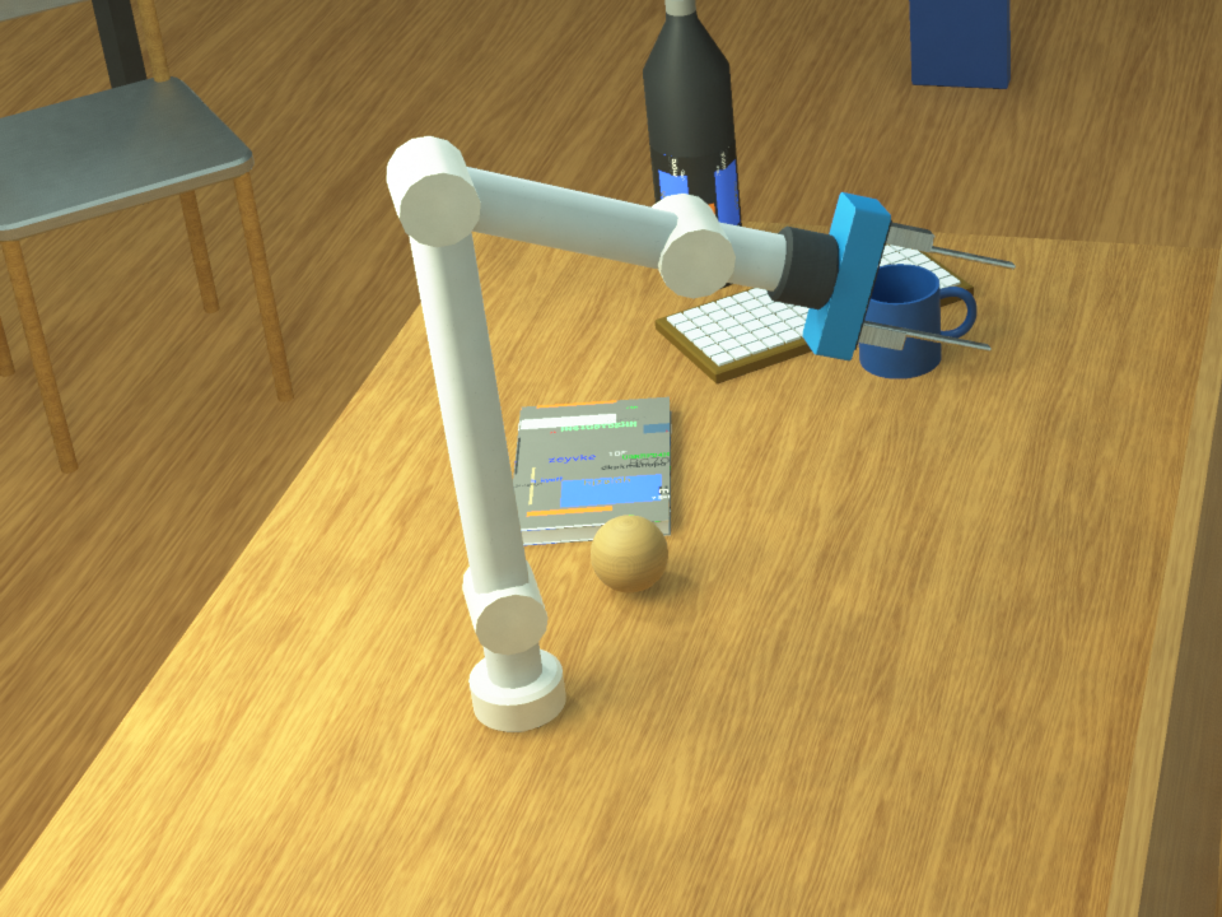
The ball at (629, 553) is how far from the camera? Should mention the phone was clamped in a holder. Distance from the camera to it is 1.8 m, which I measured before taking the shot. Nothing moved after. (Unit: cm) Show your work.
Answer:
Distance = 180.0 cm (as stated)
So the depth is 180.0 cm.
